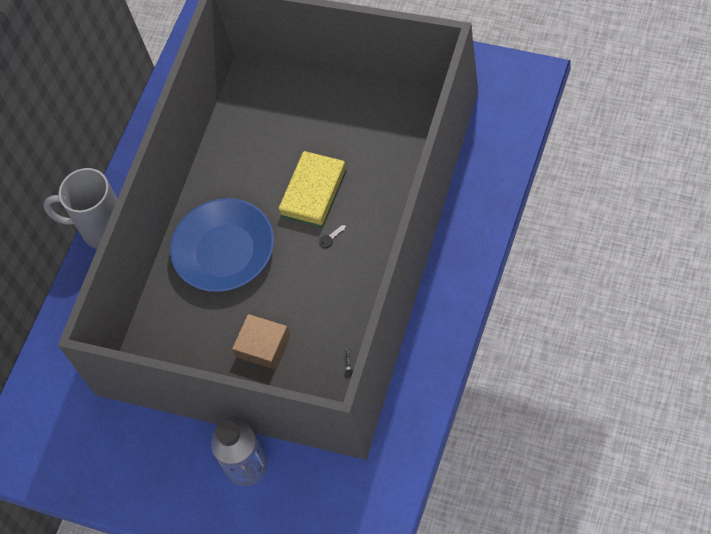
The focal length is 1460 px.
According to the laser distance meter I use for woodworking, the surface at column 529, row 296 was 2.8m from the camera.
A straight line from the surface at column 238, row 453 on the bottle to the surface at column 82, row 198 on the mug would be 0.5m long.
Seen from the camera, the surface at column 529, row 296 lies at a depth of 2.8m.
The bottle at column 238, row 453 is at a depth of 1.84m.
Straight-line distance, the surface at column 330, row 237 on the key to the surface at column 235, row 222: 0.14m.
